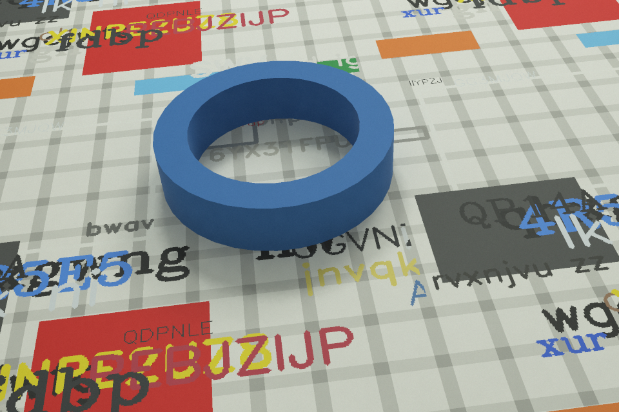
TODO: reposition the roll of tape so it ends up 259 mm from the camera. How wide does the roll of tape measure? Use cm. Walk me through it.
Depth ≈ 33.3 cm
Opposite edges: (155, 155), (393, 155)
Apparent span = 393 − 155 = 238 px
Focal length ≈ 780 px
Actual span = depth × apparent span / focal length = 33.3 × 238 / 780 = 10.2 cm
